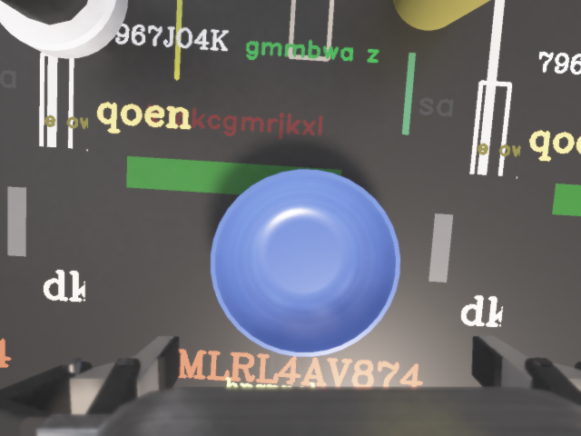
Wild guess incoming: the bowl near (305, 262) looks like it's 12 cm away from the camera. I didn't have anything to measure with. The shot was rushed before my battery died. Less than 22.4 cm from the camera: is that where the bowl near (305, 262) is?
No.
